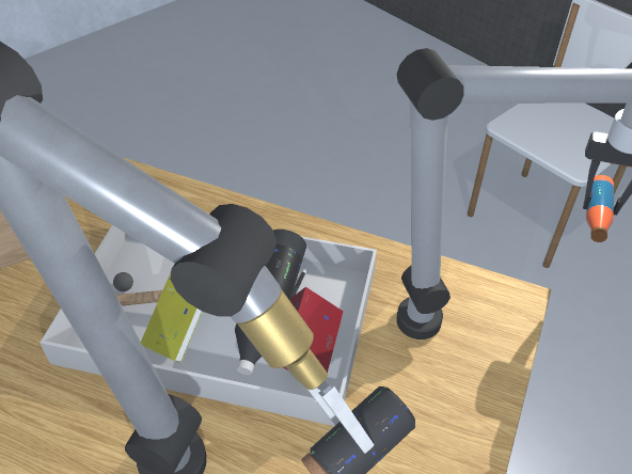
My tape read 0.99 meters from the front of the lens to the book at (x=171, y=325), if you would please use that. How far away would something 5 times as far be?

4.95 meters.

